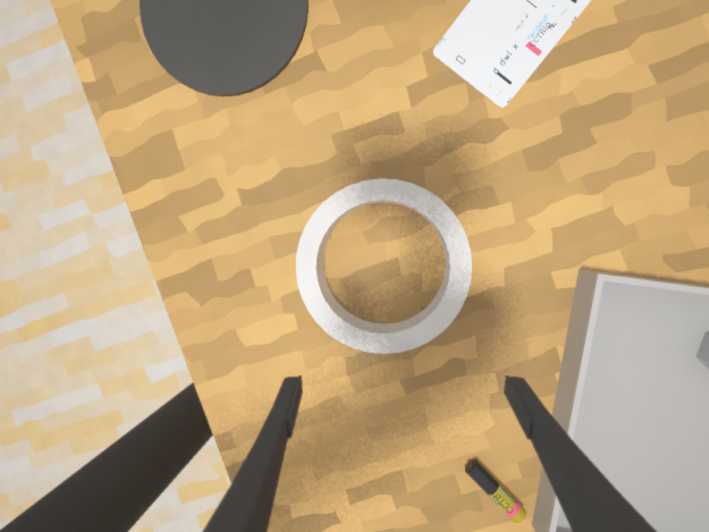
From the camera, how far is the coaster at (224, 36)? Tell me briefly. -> 25.2 centimetres from the camera.
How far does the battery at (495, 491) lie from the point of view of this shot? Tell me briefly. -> Around 25.5 centimetres.
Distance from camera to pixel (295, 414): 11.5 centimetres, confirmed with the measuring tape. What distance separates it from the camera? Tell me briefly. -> Depth: 11.5 centimetres.
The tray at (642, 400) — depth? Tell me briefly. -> That's 24.8 centimetres.
